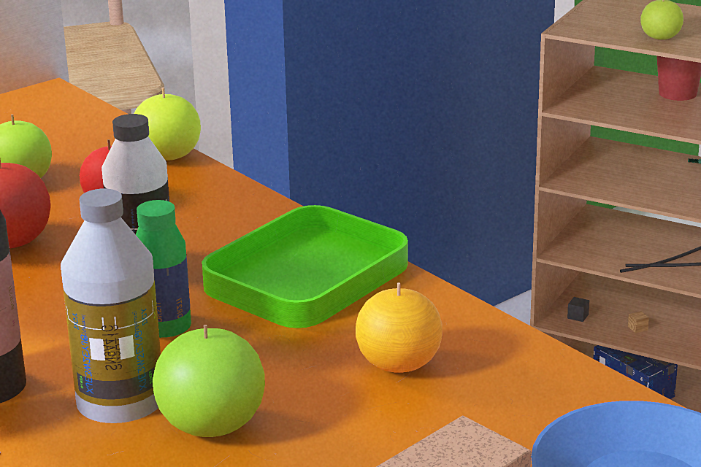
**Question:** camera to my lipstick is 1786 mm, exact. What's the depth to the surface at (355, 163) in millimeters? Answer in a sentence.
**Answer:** It's roughly 2727 mm from the lens.

